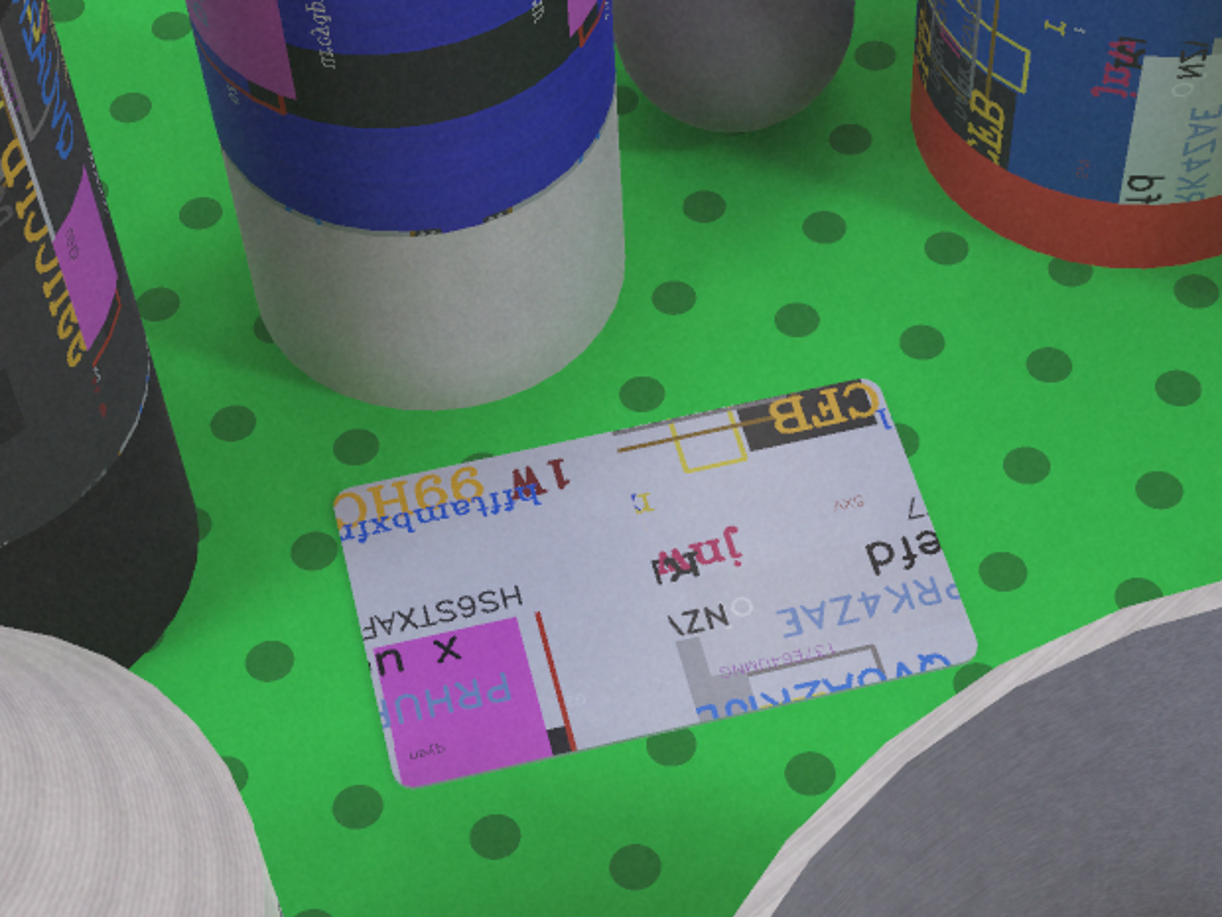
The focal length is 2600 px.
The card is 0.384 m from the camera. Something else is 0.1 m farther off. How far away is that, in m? 0.484 m
